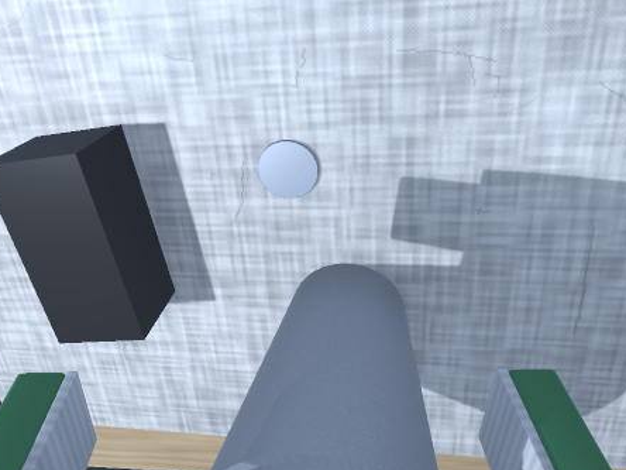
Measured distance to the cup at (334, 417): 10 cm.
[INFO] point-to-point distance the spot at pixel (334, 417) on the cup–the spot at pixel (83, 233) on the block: 8 cm
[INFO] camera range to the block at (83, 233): 14 cm
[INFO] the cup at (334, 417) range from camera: 10 cm
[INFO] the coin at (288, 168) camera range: 15 cm
